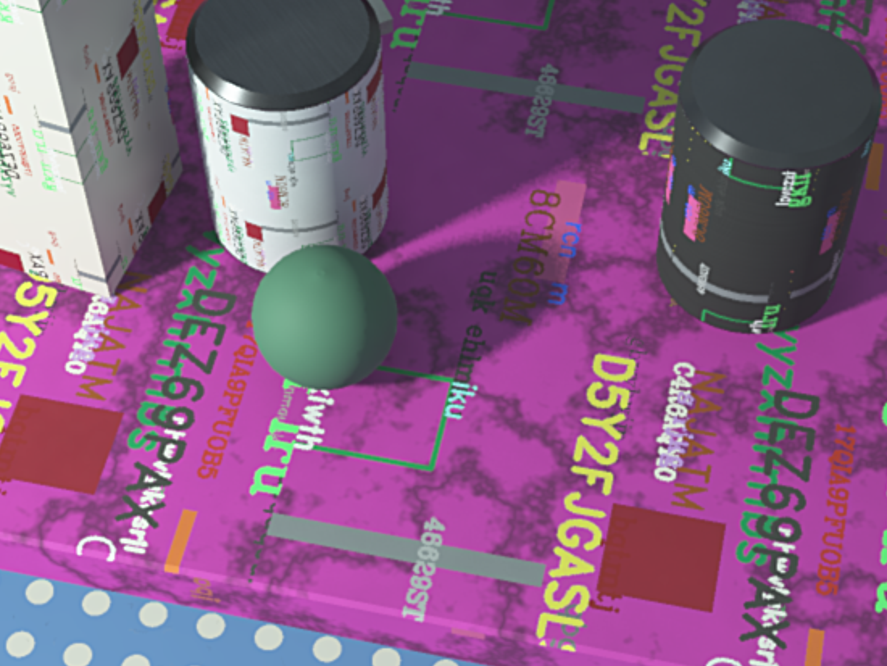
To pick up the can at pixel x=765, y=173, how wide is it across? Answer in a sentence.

The span of the can at pixel x=765, y=173 from edge to edge is 0.072 m.

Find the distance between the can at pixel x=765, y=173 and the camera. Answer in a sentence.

The can at pixel x=765, y=173 sits 0.709 m from the camera.

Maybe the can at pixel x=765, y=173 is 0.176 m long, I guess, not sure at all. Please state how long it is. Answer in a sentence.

The true length of the can at pixel x=765, y=173, not its pixel size, is 0.125 m.

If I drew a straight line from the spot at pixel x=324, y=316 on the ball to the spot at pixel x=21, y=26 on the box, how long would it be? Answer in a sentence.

Between the spot at pixel x=324, y=316 on the ball and the spot at pixel x=21, y=26 on the box, the distance is 0.153 m.

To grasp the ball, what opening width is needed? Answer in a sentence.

The physical width of the ball comes out to 0.055 m.

